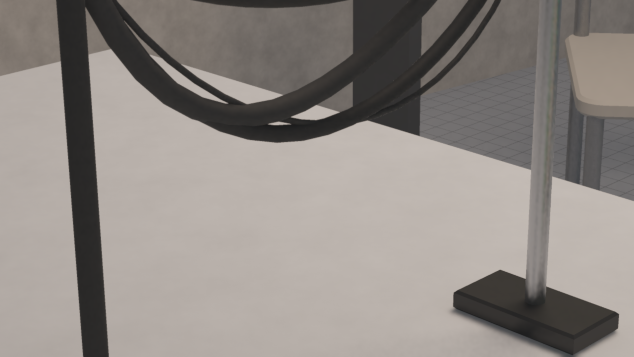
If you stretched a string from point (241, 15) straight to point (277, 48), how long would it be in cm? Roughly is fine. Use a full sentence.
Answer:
Point (241, 15) and point (277, 48) are 14 centimeters apart.
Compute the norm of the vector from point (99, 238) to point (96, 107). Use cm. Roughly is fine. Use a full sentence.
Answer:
The 3D distance between point (99, 238) and point (96, 107) comes to 78 centimeters.
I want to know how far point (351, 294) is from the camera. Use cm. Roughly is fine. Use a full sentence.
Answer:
The depth at point (351, 294) is 102 centimeters.
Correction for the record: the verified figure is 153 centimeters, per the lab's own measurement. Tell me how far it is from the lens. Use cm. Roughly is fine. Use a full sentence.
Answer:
The camera sees point (351, 294) at a depth of 153 centimeters.
